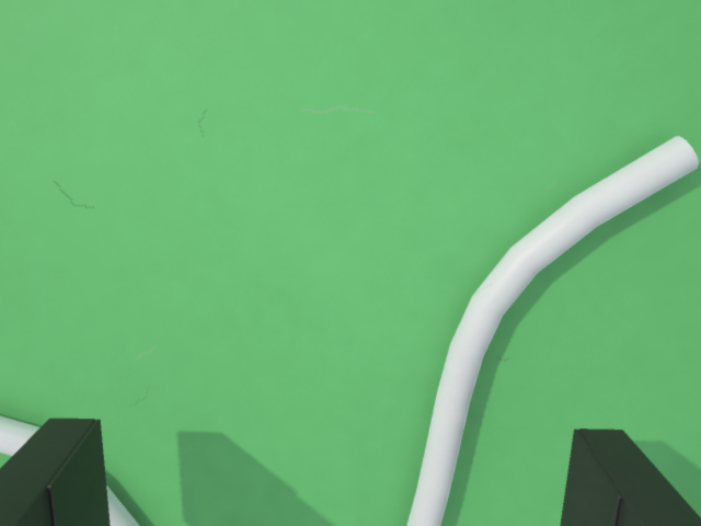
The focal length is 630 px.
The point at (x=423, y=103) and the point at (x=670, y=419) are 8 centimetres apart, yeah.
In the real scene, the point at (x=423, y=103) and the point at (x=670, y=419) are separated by 8 centimetres, point to point.
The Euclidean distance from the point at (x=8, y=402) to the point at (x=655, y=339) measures 12.6 centimetres.
